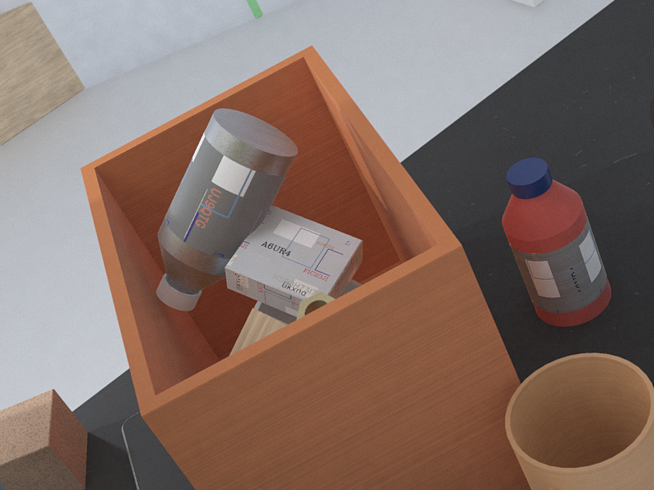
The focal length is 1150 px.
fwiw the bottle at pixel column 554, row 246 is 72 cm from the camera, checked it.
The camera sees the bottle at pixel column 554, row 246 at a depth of 72 cm.
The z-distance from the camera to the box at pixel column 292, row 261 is 68.3 cm.
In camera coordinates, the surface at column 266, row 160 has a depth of 66.8 cm.
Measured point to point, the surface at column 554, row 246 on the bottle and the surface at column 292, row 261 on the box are 16.7 cm apart.
